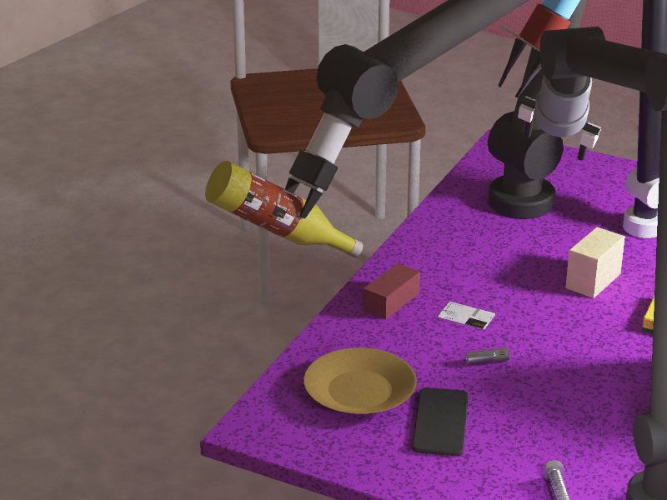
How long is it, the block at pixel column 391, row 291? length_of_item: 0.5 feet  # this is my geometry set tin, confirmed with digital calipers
~0.4 feet
